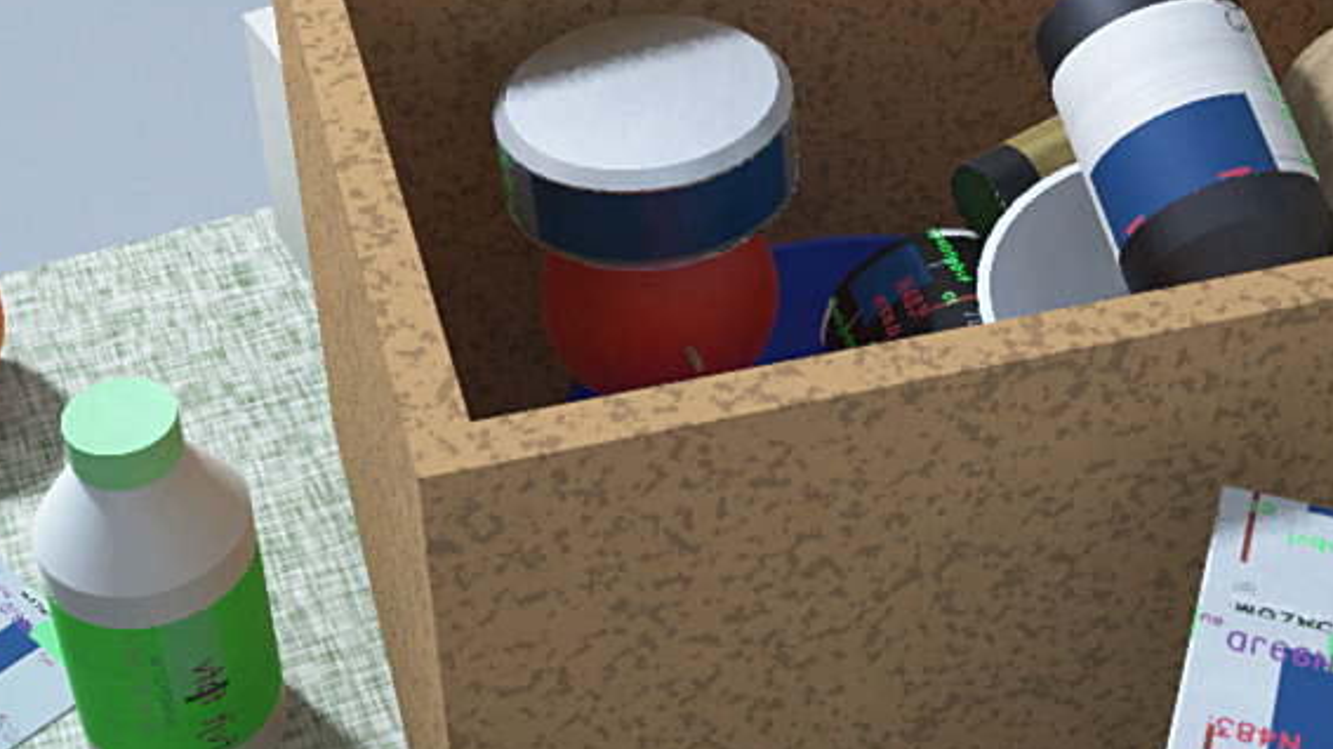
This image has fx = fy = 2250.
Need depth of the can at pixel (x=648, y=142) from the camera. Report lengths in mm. 613 mm
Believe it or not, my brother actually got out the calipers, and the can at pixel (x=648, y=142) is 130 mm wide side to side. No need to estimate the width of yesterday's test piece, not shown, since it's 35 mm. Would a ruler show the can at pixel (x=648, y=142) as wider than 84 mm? yes
